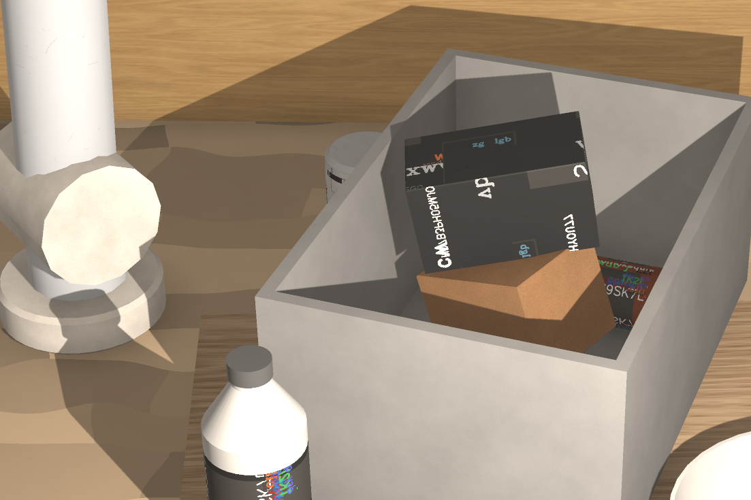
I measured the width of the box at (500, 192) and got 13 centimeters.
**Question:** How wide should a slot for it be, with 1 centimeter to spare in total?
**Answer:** 14 centimeters.

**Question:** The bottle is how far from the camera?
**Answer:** 135 centimeters.

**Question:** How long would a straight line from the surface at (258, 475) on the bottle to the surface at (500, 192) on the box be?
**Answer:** 28 centimeters.

